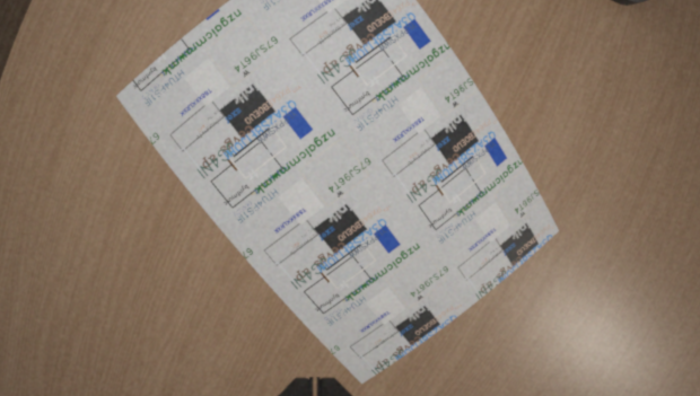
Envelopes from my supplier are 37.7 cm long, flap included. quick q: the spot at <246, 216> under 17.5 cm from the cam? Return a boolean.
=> False
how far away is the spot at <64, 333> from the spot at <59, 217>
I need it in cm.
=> 10.6 cm.
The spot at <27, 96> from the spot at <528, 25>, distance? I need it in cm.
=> 39.2 cm.
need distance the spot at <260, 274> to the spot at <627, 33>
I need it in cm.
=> 37.7 cm.
